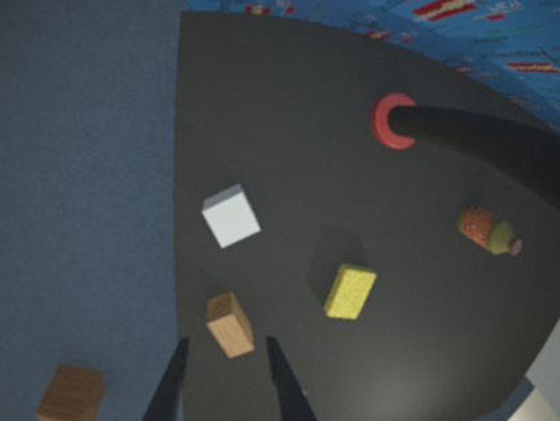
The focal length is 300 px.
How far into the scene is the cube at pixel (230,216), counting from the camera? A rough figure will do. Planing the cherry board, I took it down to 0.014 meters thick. 0.39 meters
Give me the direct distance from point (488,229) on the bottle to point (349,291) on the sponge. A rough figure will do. 0.29 meters
